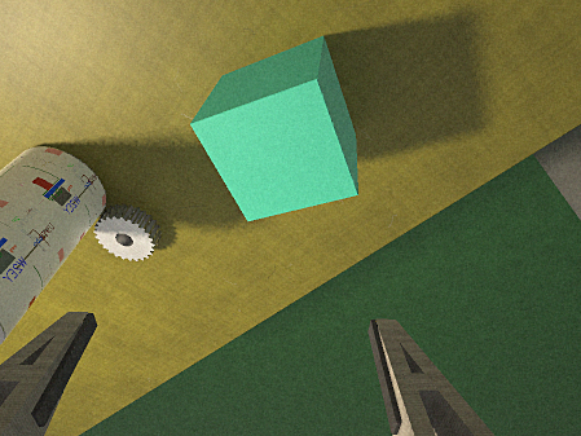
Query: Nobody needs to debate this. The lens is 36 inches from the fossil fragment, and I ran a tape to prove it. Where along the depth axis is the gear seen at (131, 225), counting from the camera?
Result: approx. 11 inches
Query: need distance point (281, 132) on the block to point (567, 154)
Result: approx. 19 inches
